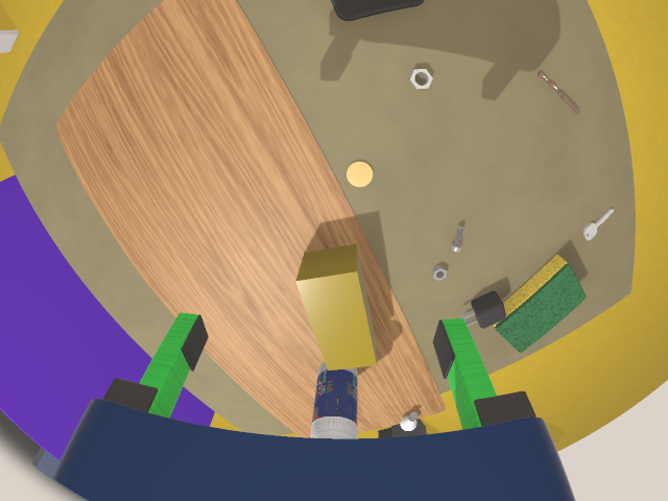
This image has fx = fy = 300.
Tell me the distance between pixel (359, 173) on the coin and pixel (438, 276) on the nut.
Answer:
My estimate is 129 millimetres.
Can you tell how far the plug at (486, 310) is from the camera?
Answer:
274 millimetres, roughly.
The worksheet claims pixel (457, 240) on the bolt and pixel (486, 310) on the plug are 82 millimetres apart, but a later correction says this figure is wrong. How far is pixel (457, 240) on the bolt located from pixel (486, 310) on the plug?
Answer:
They're about 83 millimetres apart.
